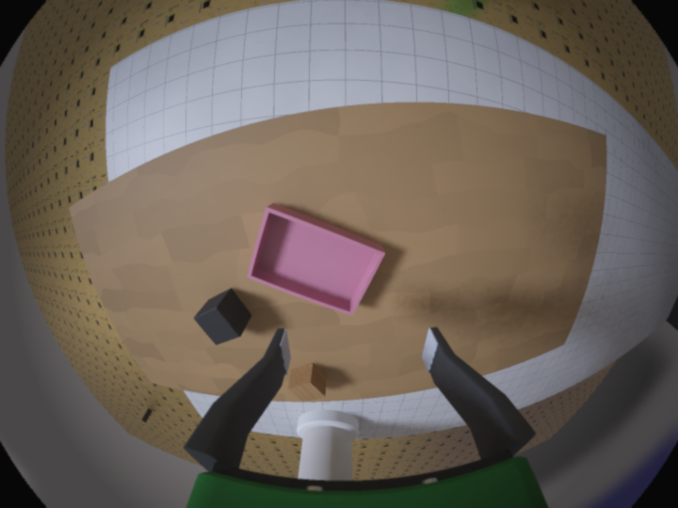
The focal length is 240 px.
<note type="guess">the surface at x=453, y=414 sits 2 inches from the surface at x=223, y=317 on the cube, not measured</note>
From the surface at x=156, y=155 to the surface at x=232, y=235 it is 4 inches.
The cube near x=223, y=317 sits 7 inches from the camera.
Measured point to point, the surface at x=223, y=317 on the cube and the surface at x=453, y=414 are 14 inches apart.
